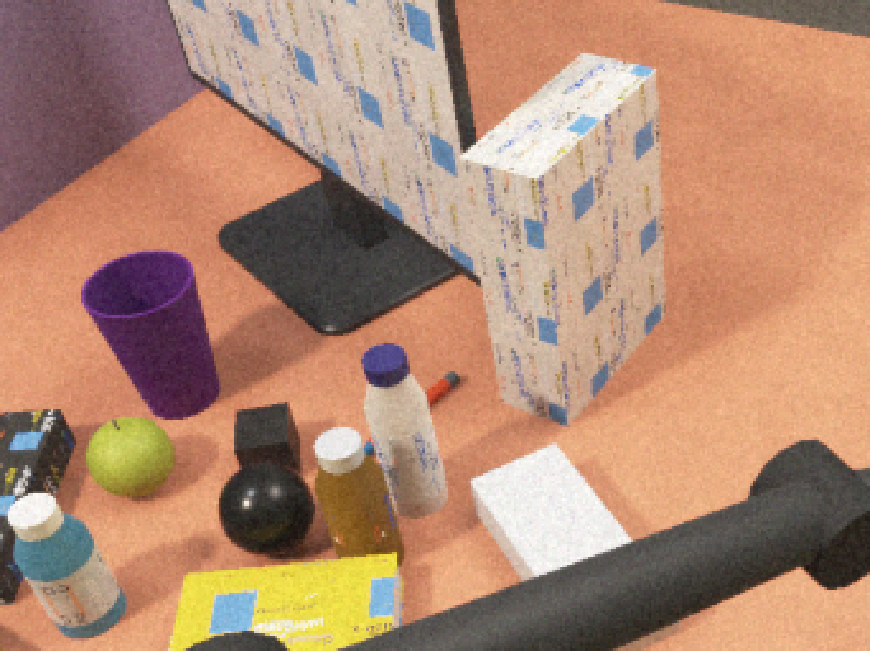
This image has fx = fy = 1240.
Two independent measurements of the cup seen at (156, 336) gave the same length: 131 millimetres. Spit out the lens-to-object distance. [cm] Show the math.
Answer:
Real size = 13.1 cm (from the question)
Endpoints: (120, 258), (210, 402)
Apparent size = sqrt((210 - 120)**2 + (402 - 258)**2) = 170 px
Distance = focal length * real size / apparent size = 1240 * 13.1 / 170 = 95.6 cm
